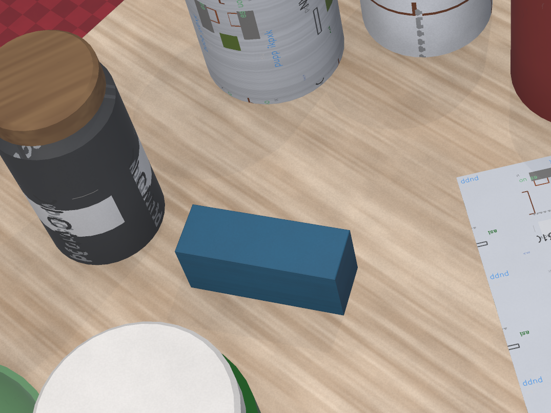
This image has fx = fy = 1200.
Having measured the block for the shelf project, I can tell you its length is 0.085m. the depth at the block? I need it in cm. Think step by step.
Physical span = 8.5 cm, as given
Edges: (178, 241), (355, 274)
Apparent span = √((355 − 178)² + (274 − 241)²) = 180 px
Distance from the camera = focal length × physical span ÷ apparent span = 1200 × 8.5 ÷ 180 = 56.7 cm
